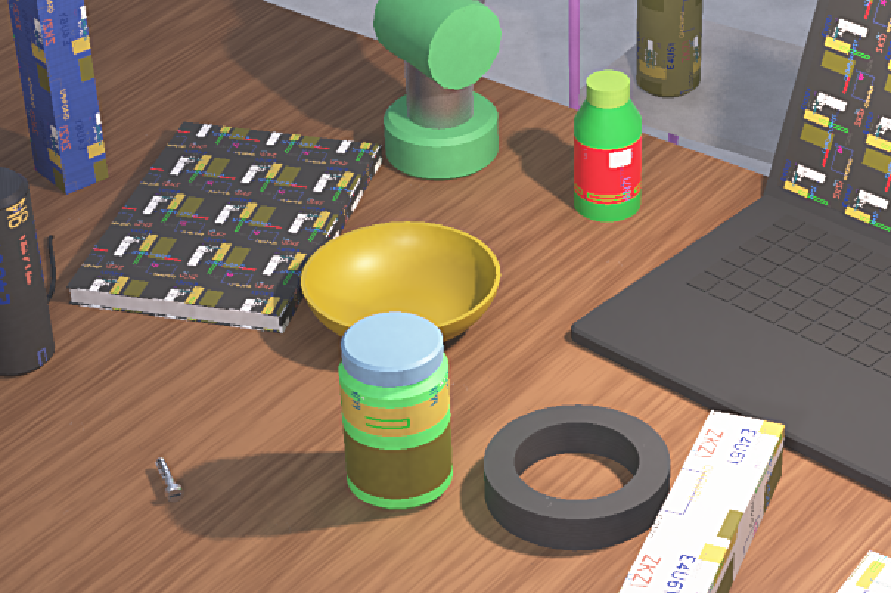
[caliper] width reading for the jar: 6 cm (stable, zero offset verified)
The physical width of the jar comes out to 6 cm.
